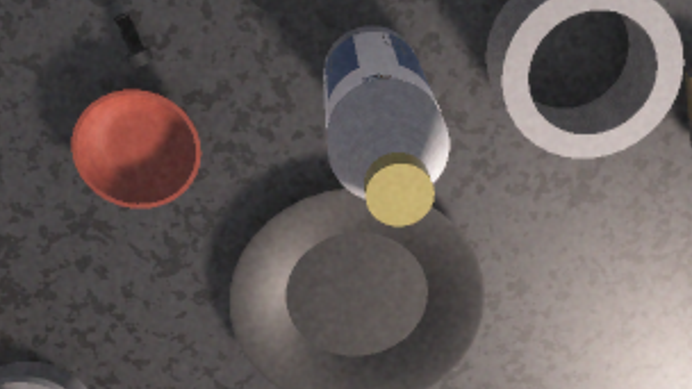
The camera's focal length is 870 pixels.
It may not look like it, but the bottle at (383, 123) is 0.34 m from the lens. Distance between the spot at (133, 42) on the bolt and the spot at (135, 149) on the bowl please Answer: Straight line: 0.062 m.
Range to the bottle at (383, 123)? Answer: That's 0.34 m.
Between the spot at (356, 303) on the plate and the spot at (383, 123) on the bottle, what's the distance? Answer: 0.199 m
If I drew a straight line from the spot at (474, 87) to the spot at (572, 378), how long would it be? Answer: 0.203 m
